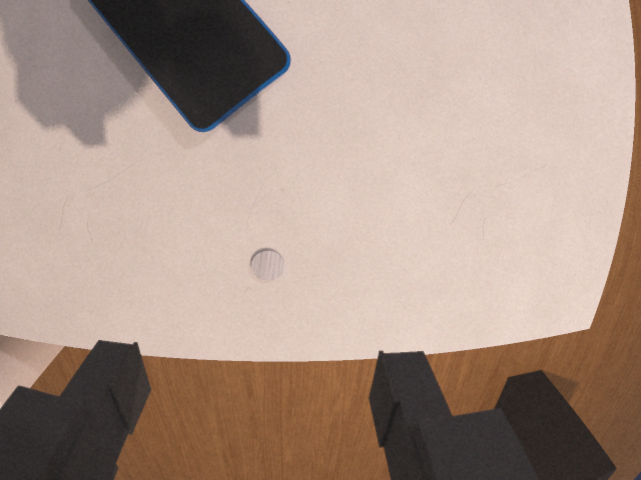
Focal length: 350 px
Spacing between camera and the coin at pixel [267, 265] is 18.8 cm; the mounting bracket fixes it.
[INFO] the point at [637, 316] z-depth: 113.5 cm
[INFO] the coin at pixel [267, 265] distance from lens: 18.8 cm
